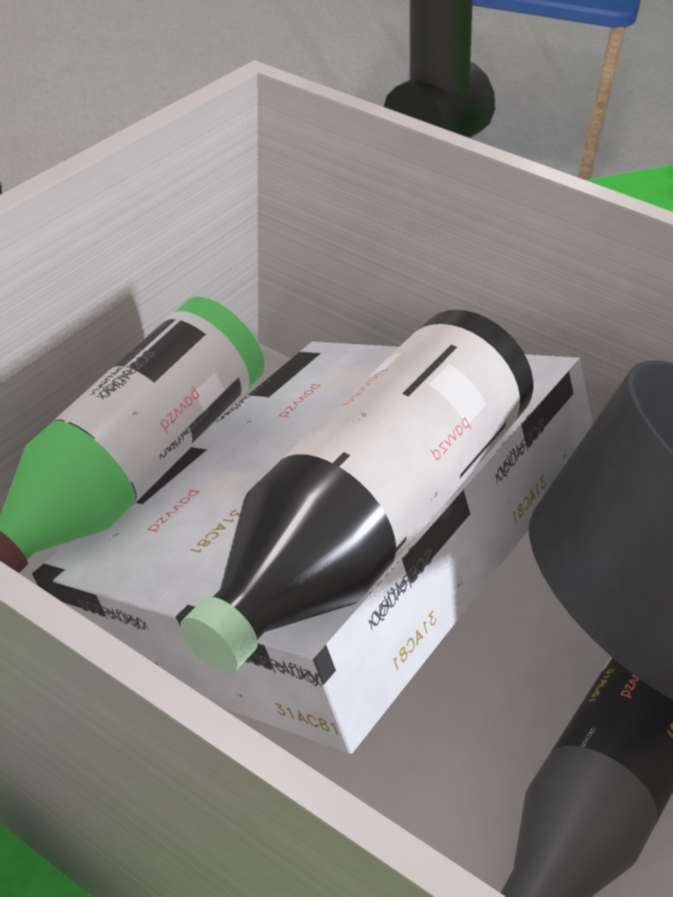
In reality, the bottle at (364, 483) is 7 cm wide.
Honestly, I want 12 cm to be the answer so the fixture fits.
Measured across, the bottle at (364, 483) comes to 7 cm.
